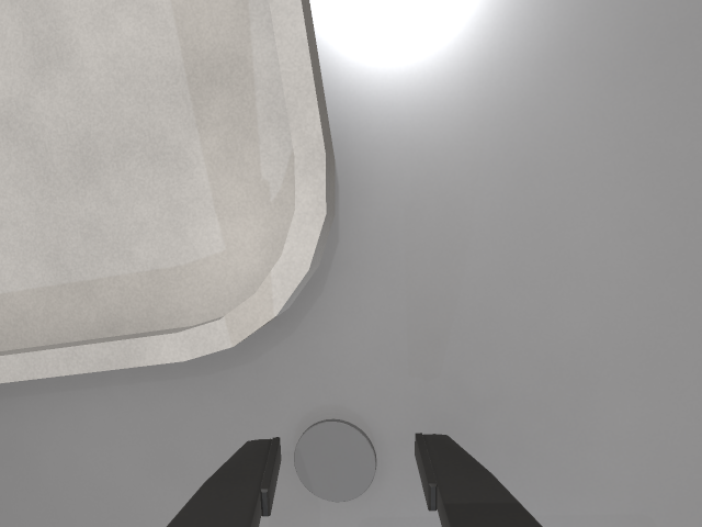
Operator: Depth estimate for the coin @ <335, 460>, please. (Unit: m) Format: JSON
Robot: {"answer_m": 0.132}
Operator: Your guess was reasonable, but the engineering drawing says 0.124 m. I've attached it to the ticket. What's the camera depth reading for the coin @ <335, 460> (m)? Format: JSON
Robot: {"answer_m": 0.124}
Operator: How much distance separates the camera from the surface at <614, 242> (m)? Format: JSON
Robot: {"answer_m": 0.111}
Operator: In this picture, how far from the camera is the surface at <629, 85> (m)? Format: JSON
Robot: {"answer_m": 0.108}
